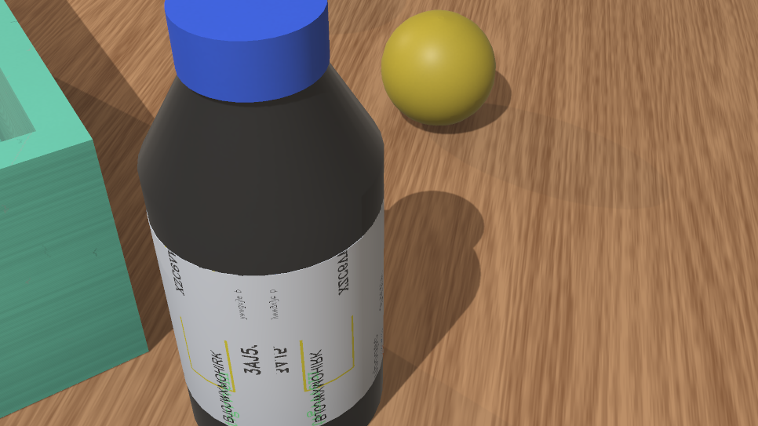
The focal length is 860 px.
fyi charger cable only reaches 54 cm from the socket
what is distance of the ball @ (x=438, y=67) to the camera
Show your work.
True size ≈ 4.1 cm
Endpoints: (381, 67), (495, 67)
Apparent size = 495 - 381 = 114 px
Depth = focal length * true size / apparent size = 860 * 4.1 / 114 = 30.9 cm
